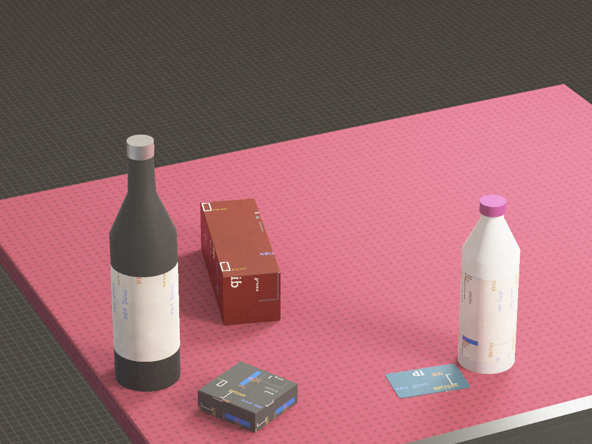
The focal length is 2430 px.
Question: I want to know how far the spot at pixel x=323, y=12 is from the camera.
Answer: 6 m

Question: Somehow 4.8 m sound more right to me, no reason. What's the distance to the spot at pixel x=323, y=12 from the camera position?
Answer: 6 m

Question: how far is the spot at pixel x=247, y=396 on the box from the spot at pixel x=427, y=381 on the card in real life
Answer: 0.22 m

